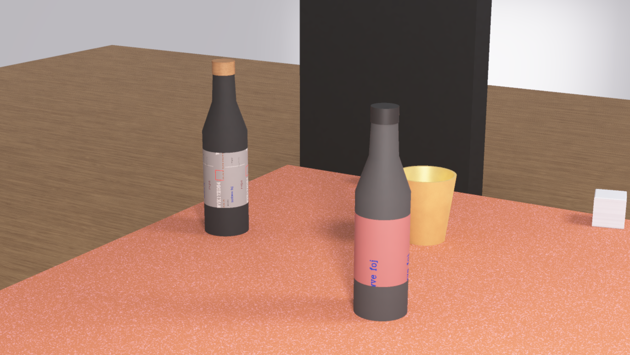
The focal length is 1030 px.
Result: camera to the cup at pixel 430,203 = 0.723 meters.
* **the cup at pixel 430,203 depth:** 0.723 meters
